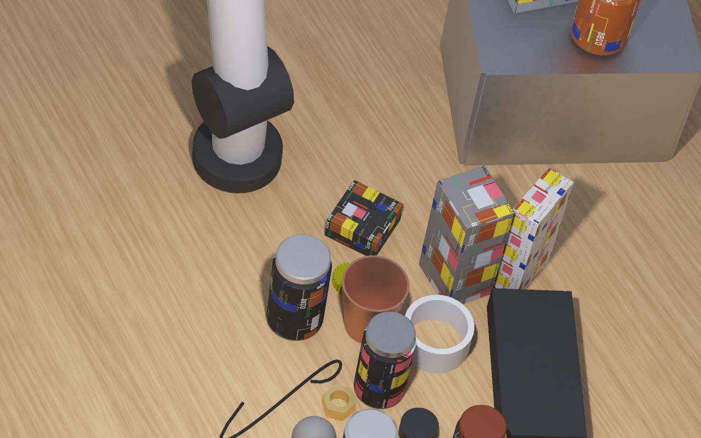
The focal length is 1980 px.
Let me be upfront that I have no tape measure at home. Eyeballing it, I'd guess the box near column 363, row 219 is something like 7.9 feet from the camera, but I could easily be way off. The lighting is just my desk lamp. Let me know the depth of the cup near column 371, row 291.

around 8.6 feet

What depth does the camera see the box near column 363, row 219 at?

around 8.8 feet

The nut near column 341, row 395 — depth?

around 8.4 feet

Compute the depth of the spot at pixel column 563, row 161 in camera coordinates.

around 9.2 feet

